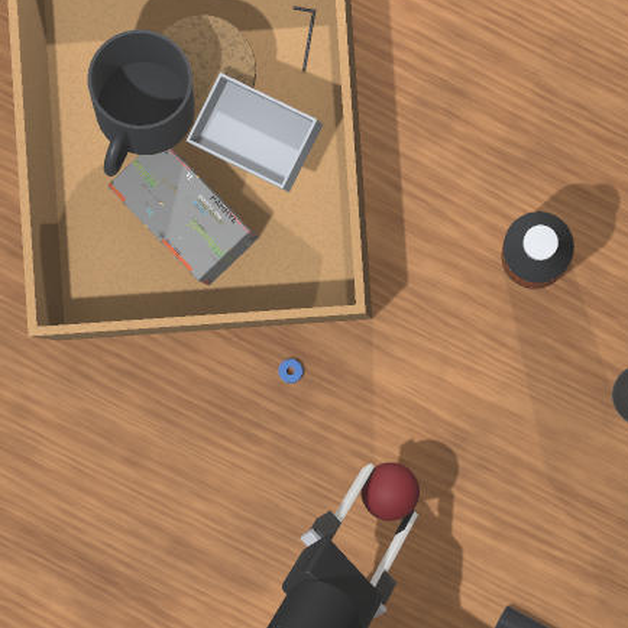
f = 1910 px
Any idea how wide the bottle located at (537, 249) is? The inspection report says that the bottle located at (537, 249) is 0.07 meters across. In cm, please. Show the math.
True span = 7.0 cm (as stated)
No estimate is needed, so the answer is 7.0 cm.
